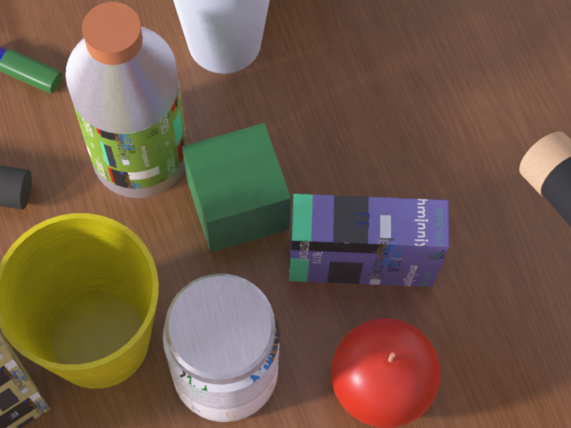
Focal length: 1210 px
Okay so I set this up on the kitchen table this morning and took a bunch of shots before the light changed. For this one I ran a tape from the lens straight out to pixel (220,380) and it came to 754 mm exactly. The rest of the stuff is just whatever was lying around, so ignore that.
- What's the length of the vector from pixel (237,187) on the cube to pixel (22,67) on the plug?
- Approx. 216 mm
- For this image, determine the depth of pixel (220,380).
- 754 mm
